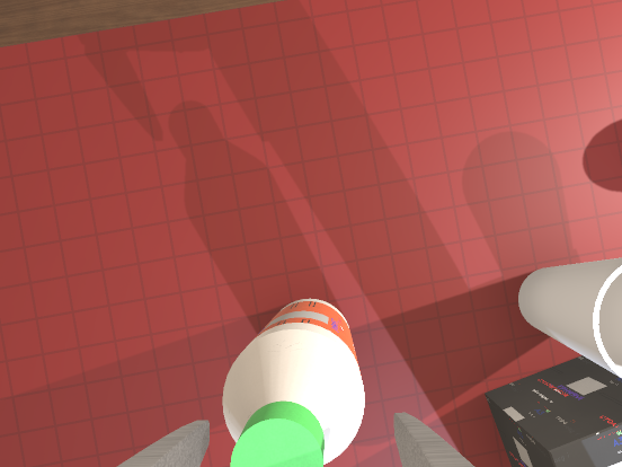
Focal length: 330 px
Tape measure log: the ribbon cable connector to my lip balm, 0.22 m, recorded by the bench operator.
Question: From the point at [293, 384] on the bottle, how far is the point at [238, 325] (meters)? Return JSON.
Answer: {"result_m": 0.147}

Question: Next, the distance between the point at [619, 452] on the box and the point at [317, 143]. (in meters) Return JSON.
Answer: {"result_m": 0.277}

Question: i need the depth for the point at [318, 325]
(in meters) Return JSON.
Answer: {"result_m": 0.171}

